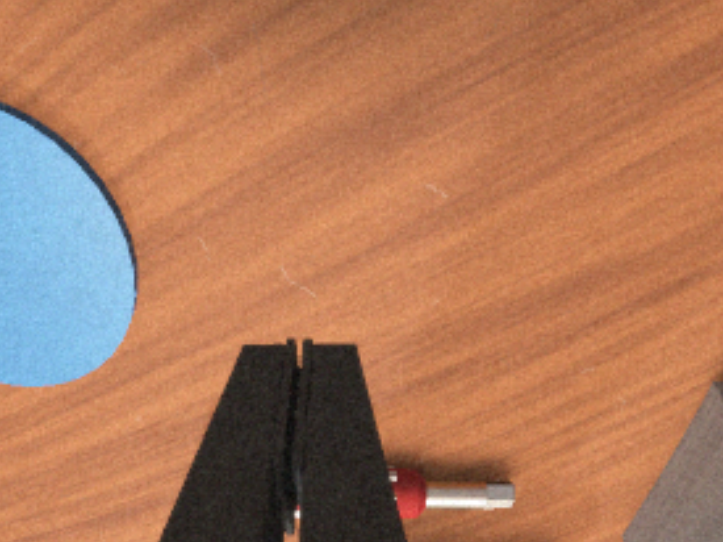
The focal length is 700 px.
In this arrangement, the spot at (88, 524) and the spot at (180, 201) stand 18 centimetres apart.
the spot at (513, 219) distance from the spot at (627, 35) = 6 centimetres
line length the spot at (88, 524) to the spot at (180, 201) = 18 centimetres
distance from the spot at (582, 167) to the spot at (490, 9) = 5 centimetres
